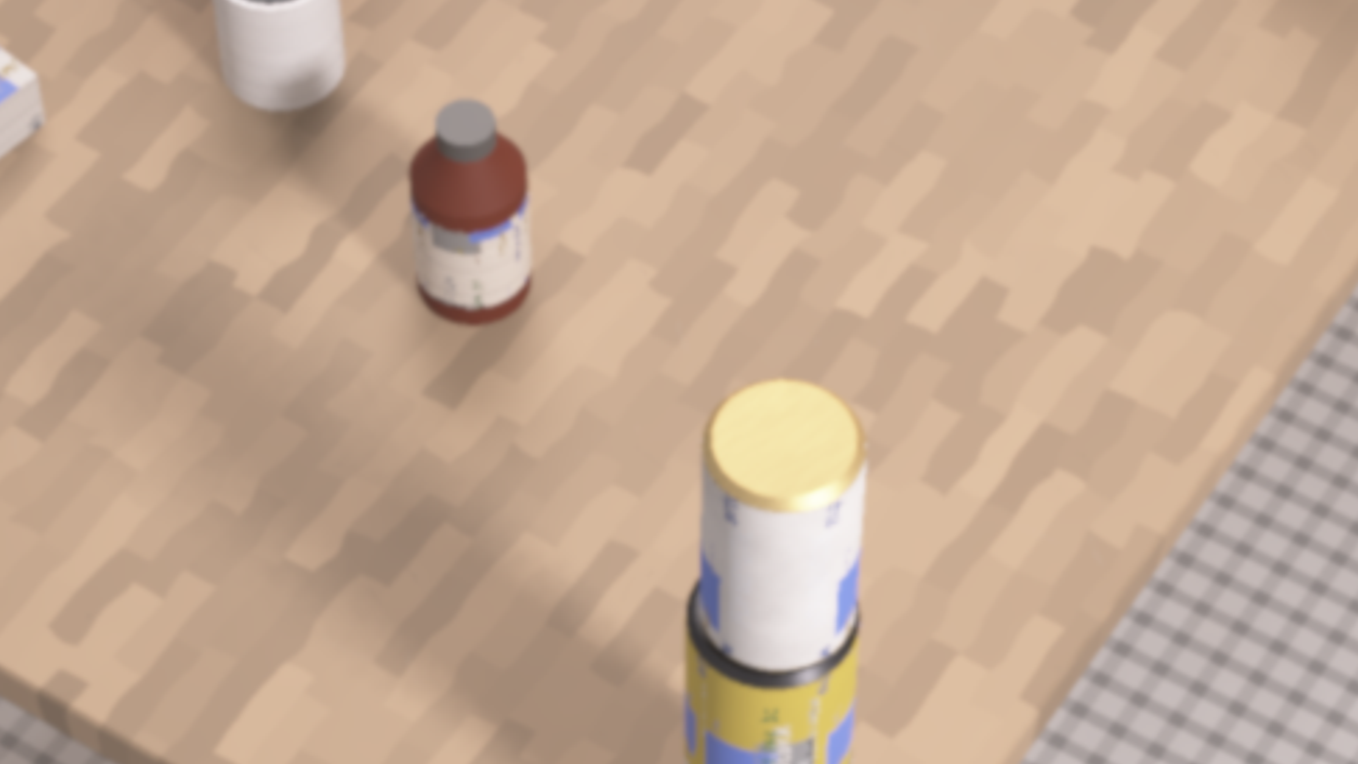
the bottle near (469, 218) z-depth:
2.09 meters
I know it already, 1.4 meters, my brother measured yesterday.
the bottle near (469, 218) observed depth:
1.4 meters
